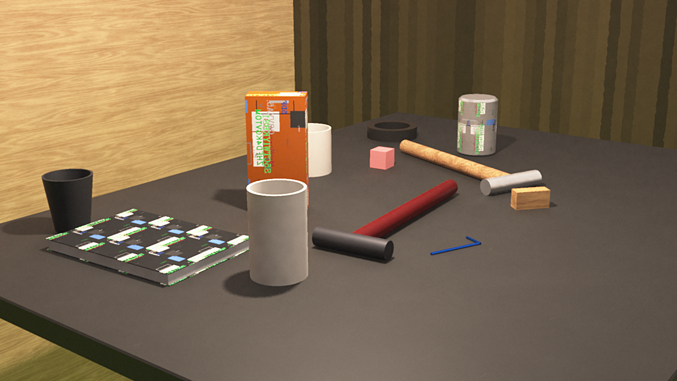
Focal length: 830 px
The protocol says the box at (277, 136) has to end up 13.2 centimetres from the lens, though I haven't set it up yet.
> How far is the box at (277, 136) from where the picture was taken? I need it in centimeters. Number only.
123.5
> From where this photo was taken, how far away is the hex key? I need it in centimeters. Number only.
110.8
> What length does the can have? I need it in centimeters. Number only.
11.7
